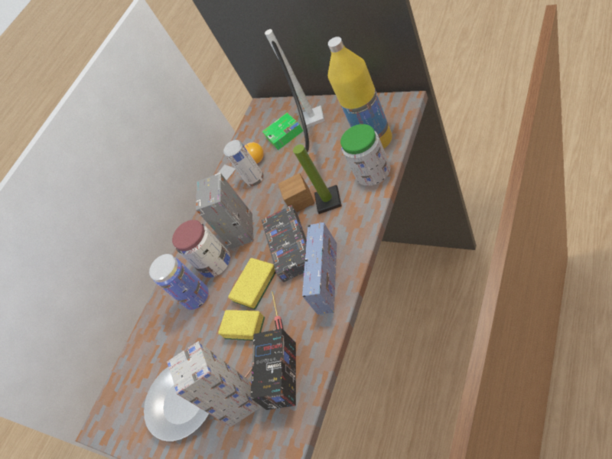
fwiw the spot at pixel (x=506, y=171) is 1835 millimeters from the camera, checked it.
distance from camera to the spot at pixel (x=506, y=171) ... 1835 millimeters
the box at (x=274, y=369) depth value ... 895 millimeters
